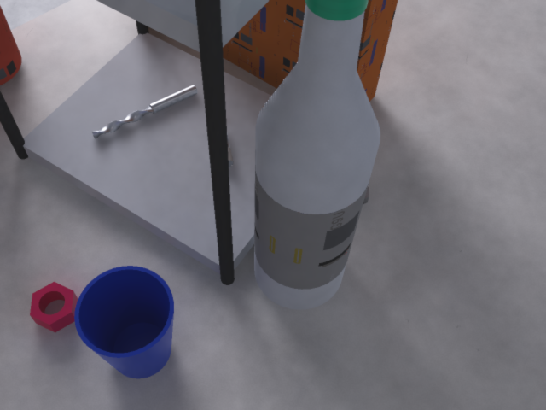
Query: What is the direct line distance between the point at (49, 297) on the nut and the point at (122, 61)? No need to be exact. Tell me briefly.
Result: Estimated: 0.26 meters.
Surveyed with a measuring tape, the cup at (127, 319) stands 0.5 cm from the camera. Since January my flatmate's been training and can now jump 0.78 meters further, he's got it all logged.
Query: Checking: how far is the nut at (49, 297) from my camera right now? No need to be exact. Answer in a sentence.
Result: I'd estimate 0.51 meters.
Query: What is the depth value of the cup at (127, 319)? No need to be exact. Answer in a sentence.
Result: About 0.5 meters, going by the photo. Is 0.5 cm a typo?
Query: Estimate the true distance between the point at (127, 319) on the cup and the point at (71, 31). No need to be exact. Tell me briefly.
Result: Close to 0.35 meters.
